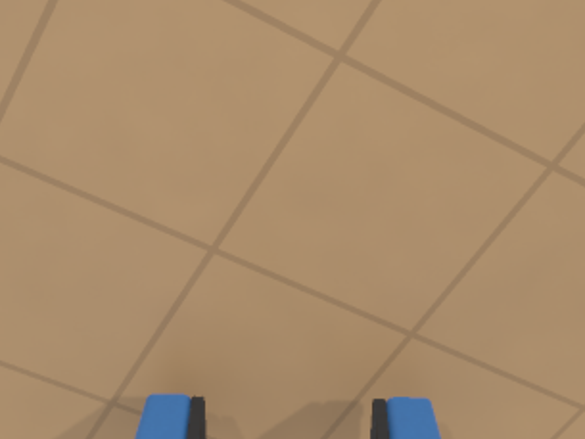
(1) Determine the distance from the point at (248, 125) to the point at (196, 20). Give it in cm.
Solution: 1.6 cm
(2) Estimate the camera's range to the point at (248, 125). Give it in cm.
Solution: 13 cm
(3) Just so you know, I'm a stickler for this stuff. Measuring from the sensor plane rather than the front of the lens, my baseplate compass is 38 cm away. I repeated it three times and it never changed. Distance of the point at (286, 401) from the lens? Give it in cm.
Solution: 15.9 cm
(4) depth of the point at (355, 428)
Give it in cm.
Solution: 16.3 cm
